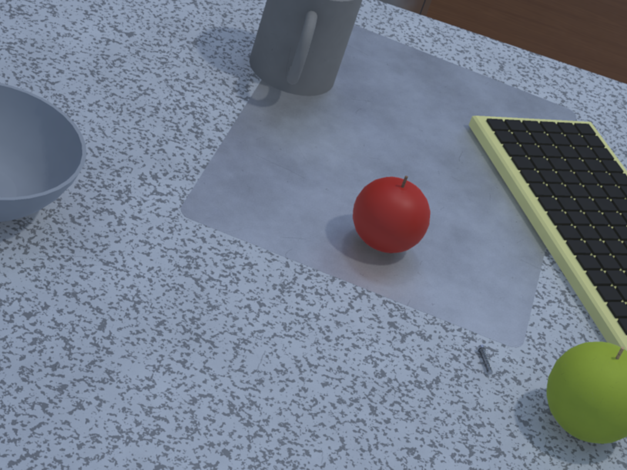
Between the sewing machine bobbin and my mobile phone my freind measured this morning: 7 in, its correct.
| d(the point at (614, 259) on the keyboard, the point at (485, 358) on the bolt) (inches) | 7 |
